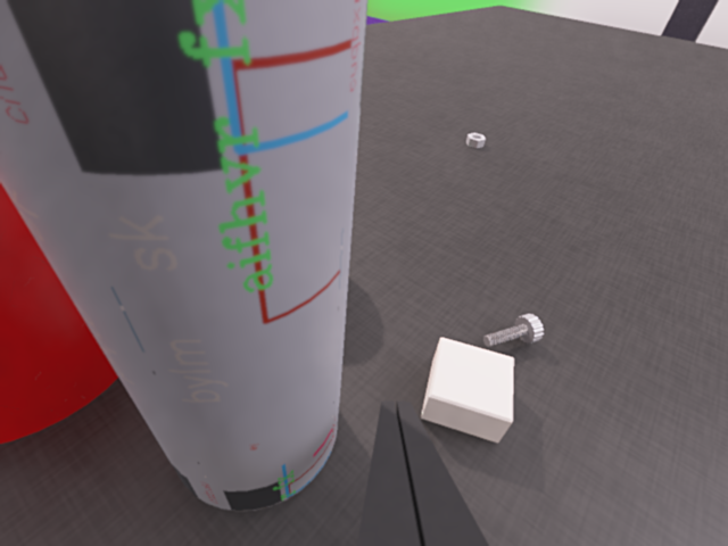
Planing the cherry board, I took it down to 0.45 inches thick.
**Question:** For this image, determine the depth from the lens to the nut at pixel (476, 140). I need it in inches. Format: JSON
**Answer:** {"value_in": 12.5}

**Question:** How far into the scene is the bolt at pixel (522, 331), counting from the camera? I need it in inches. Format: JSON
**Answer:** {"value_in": 6.5}

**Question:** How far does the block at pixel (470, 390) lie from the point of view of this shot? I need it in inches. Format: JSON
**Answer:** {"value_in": 5.2}

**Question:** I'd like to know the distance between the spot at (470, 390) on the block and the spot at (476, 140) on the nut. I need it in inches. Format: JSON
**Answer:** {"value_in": 9.5}

